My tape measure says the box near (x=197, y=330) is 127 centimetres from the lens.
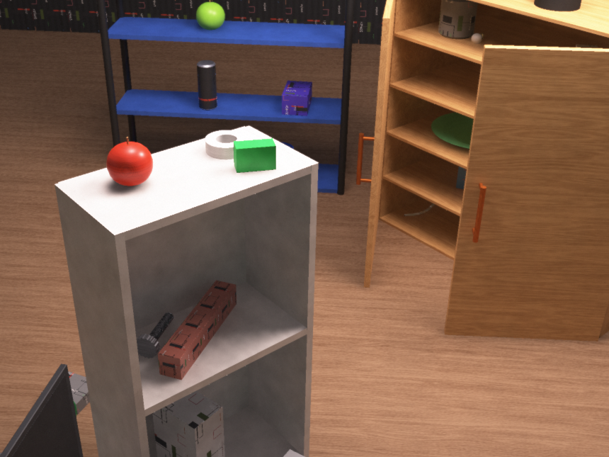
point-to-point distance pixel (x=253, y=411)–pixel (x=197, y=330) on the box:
41 centimetres
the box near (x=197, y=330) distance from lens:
127 centimetres
